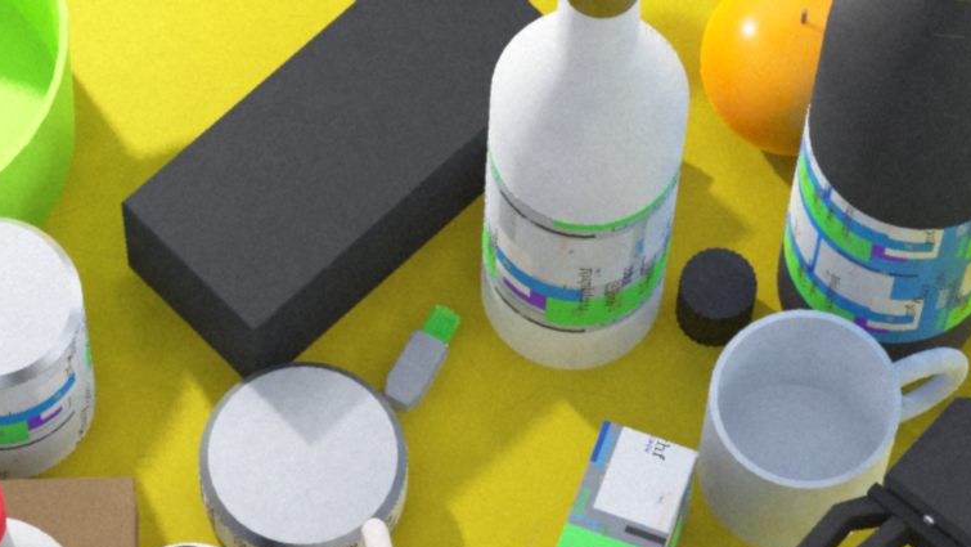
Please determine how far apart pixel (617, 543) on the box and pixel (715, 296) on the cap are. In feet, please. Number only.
0.5
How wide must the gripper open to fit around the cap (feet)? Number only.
0.1
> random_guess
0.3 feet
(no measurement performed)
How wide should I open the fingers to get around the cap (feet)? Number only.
0.1
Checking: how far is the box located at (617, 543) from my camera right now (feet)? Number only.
6.3
